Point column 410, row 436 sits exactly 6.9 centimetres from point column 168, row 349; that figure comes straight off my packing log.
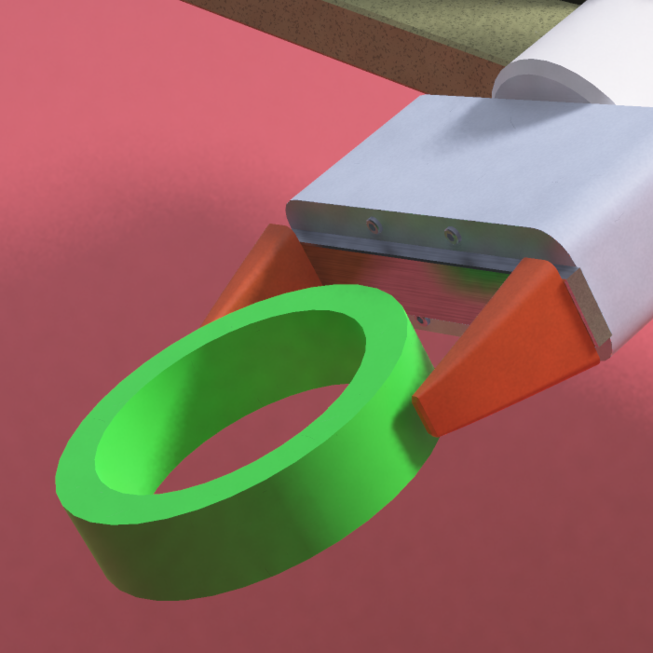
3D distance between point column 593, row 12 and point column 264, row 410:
112.2 centimetres
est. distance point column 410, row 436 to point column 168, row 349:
6.9 centimetres
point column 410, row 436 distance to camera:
45.6 centimetres
